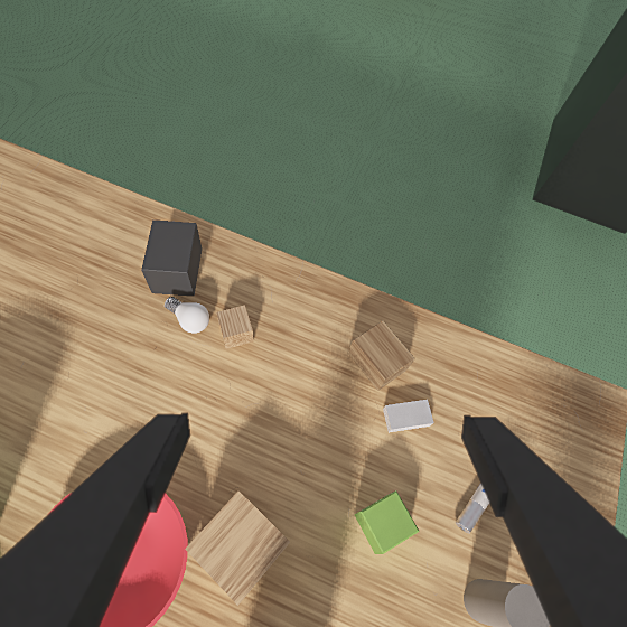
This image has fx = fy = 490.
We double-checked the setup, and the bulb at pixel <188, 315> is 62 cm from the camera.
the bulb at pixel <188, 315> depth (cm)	62
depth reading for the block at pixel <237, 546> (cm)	48
